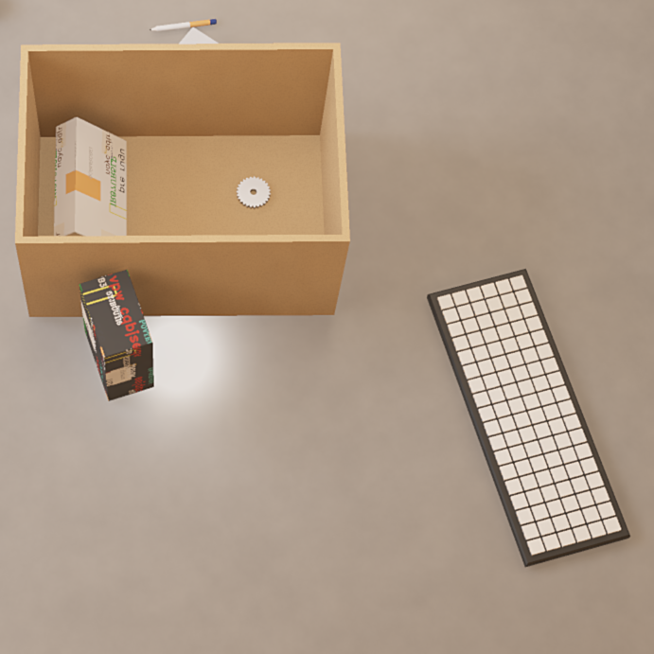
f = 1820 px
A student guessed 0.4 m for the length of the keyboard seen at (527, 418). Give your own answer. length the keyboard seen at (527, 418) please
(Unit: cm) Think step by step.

Depth: about 219.7 cm
Endpoints: (479, 281), (577, 551)
Apparent span = sqrt((577 - 479)^2 + (551 - 281)^2) = 287 px
True span = depth * apparent span / focal length = 219.7 * 287 / 1820 = 34.6 cm
